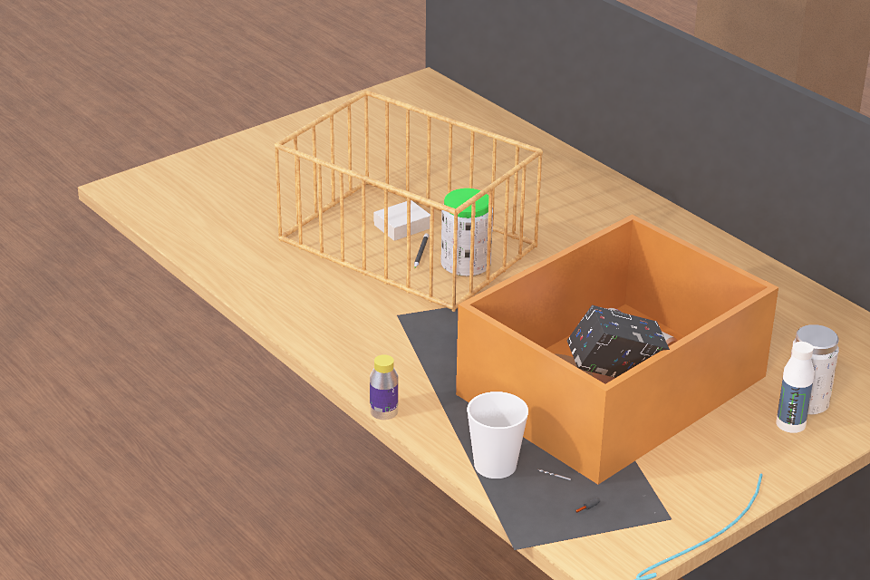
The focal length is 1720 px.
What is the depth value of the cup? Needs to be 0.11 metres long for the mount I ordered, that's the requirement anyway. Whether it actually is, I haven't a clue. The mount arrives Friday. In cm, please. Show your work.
Real span ≈ 12.6 cm
Edge pixels: (497, 391), (497, 478)
Apparent span = 478 - 391 = 87 px
Distance from the camera = focal length × real span / apparent span = 1720 × 12.6 / 87 = 249.1 cm
